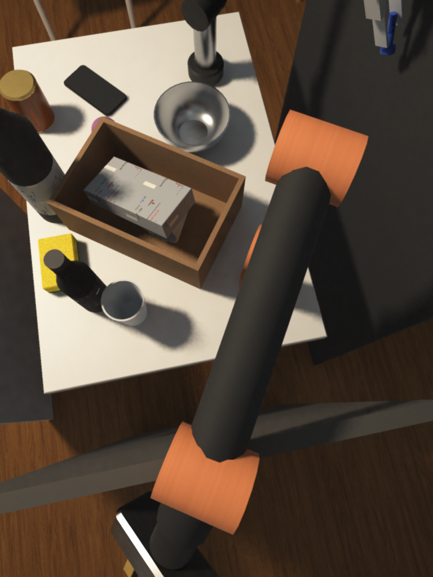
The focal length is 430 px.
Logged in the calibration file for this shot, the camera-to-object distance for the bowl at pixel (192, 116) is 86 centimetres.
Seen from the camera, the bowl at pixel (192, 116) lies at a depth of 86 centimetres.
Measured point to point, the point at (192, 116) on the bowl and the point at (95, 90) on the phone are 20.7 centimetres apart.
